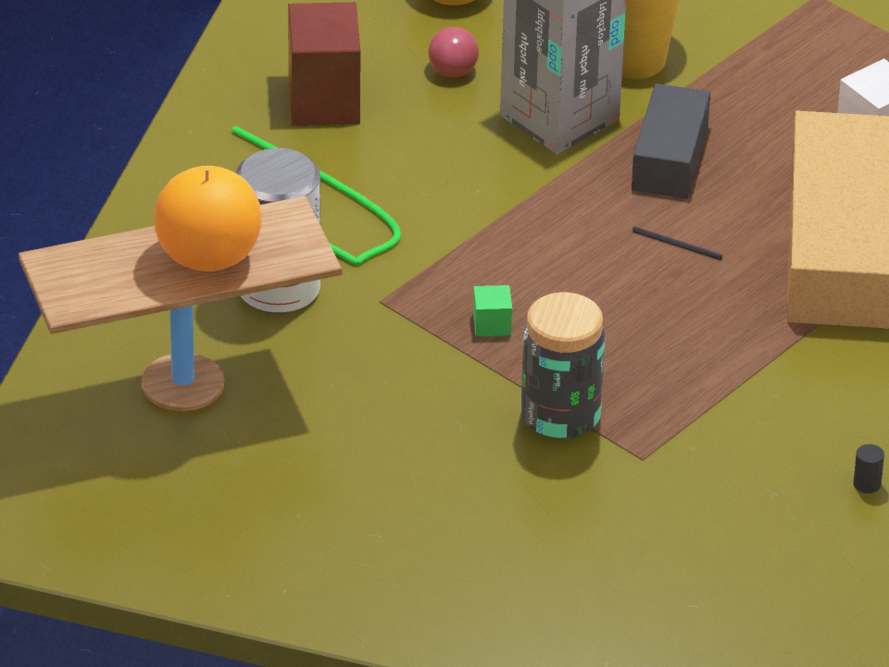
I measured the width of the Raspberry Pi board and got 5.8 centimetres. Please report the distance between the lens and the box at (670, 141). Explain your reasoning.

True span ≈ 5.3 cm
Edge pixels: (639, 131), (701, 149)
Span in the image = sqrt((701 - 639)^2 + (149 - 131)^2) = 65 px
Focal length ≈ 4750 px
Depth = focal length * true span / span in the image = 4750 * 5.3 / 65 = 387.3 cm
